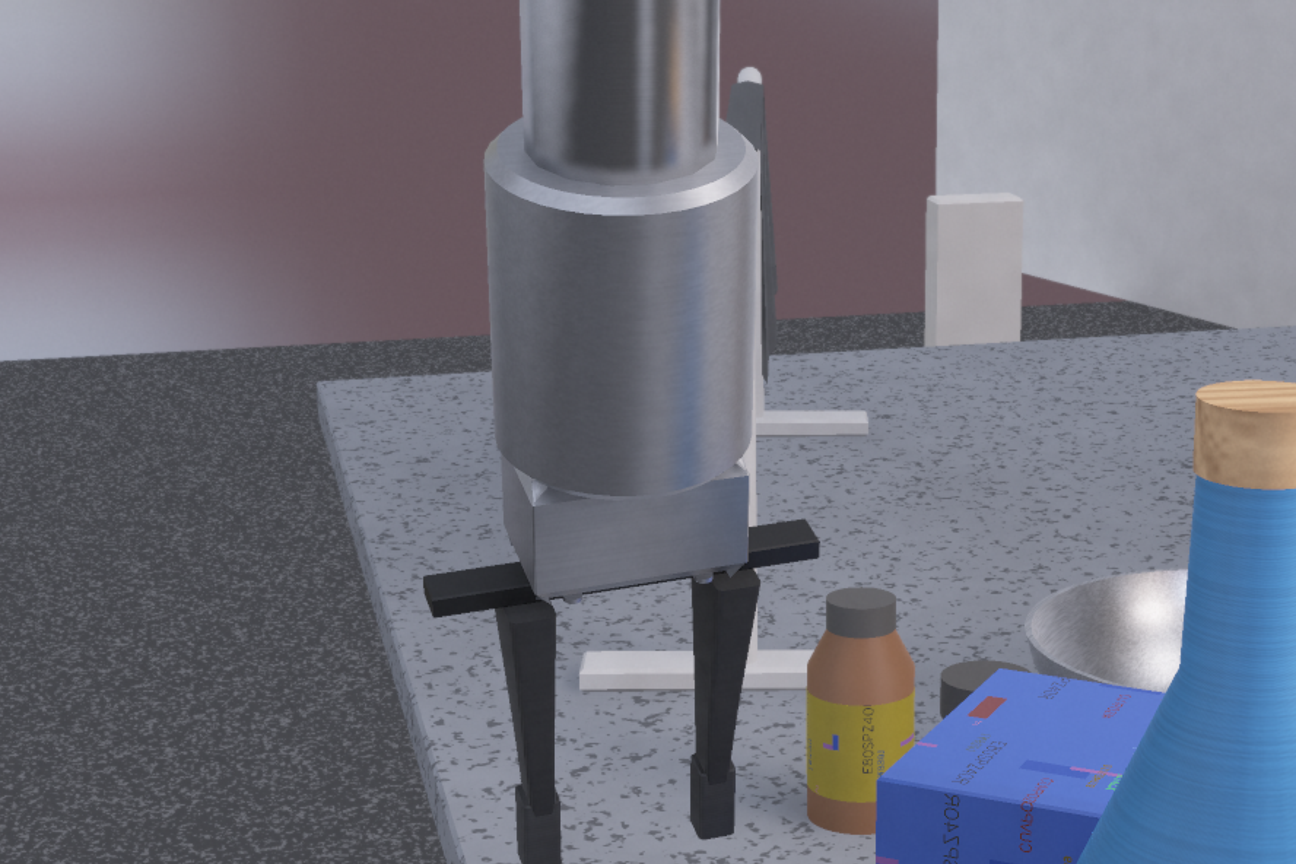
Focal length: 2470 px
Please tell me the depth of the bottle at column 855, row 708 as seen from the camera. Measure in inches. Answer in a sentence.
The depth is 40.9 inches.

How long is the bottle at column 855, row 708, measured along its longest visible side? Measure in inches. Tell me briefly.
4.2 inches end to end.

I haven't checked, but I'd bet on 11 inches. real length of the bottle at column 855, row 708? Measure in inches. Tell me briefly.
close to 4.2 inches

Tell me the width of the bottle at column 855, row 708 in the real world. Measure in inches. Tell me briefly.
Somewhere near 1.8 inches.

